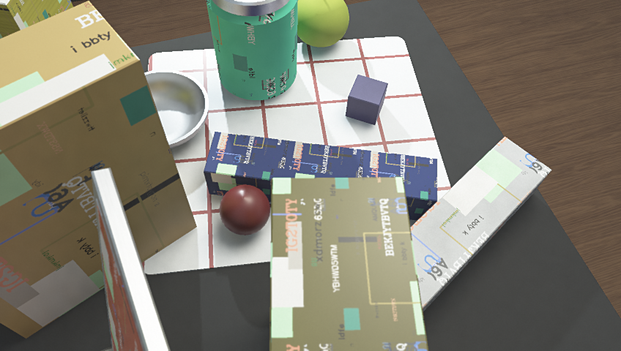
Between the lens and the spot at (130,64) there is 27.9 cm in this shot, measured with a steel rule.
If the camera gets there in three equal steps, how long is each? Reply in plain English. That would be 9.3 cm.
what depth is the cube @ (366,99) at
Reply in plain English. The cube @ (366,99) sits 49.6 cm from the camera.
